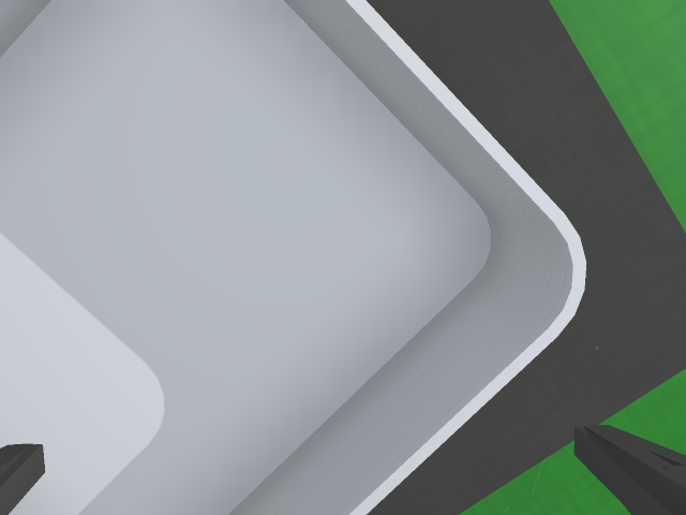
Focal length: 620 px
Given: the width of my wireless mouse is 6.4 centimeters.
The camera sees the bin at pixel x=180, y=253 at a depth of 27.2 centimeters.
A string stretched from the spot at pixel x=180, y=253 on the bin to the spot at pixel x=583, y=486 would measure 22.5 centimeters.
